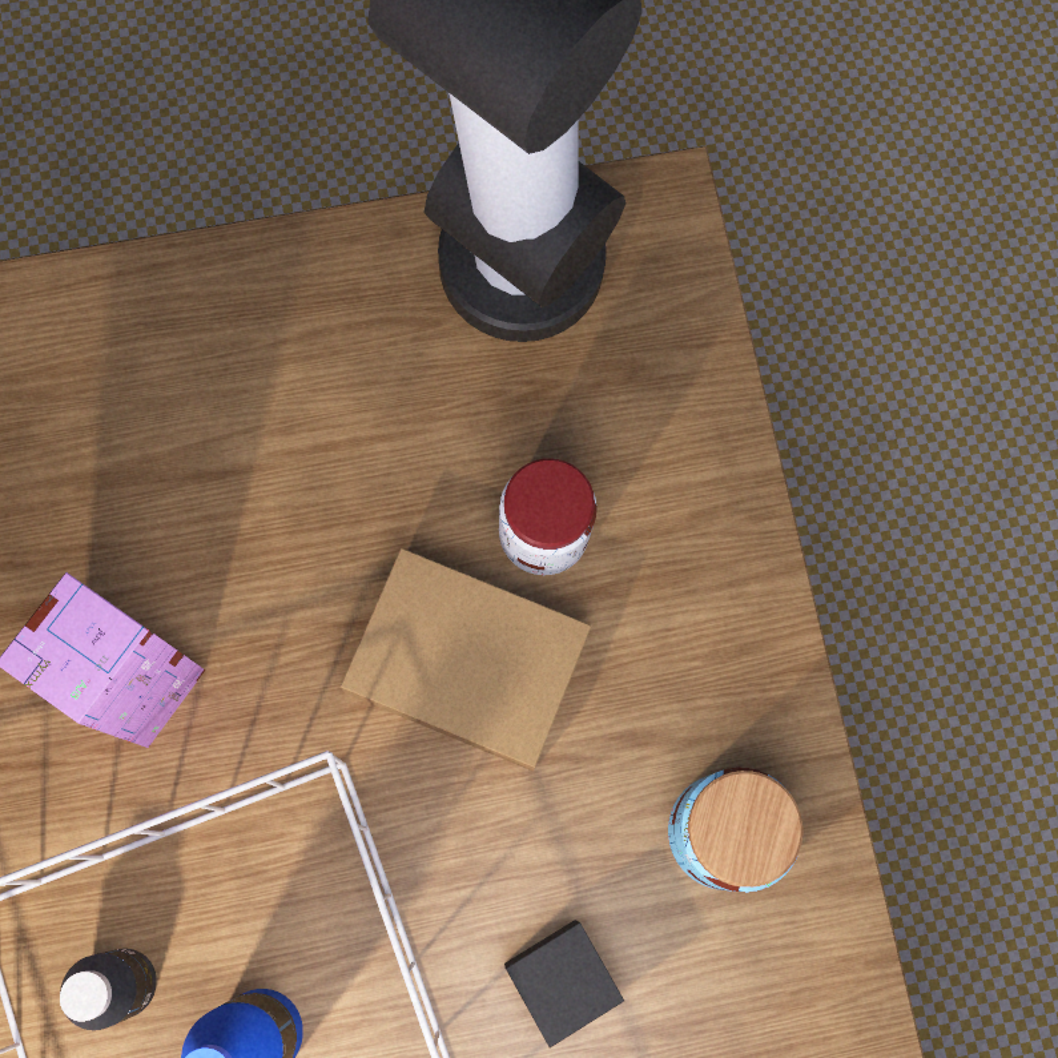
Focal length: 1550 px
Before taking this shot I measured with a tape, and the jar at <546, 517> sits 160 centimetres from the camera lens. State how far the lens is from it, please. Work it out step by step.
Distance from the camera: about 160.0 cm, as given
Answer: 160.0 cm
